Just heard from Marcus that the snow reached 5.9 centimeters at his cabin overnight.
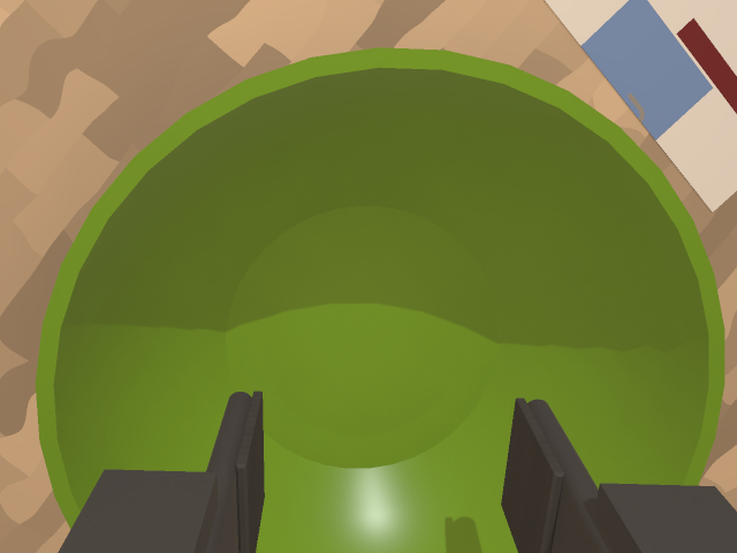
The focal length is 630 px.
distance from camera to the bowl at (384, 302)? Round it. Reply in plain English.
The bowl at (384, 302) sits about 15 centimeters away.
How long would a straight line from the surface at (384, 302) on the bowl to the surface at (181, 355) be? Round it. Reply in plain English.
The distance is about 5 centimeters.
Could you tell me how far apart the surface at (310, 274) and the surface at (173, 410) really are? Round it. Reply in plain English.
That's roughly 4 centimeters.
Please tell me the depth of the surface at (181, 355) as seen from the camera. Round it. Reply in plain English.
Roughly 14 centimeters from the viewpoint.
